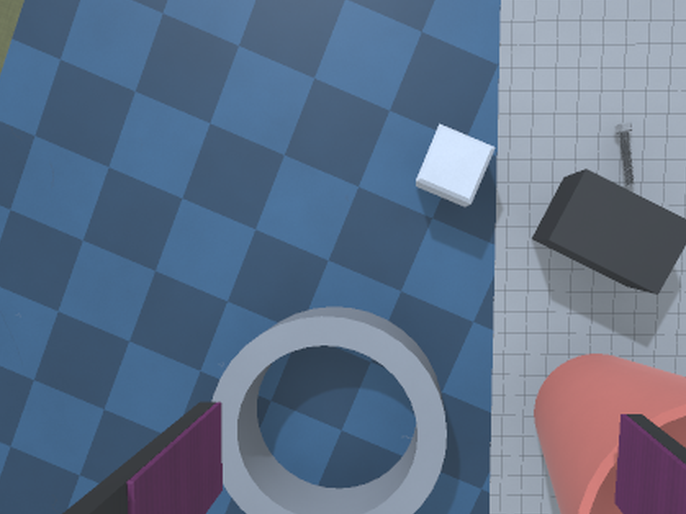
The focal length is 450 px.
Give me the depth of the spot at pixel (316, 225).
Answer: I'd estimate 209 mm.
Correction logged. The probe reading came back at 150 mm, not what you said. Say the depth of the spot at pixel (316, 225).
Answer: 150 mm.
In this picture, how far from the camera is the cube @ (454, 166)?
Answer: It's 125 mm away.
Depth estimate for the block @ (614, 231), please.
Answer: It's 117 mm away.
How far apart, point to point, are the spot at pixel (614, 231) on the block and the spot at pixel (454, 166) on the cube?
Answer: Straight line: 49 mm.
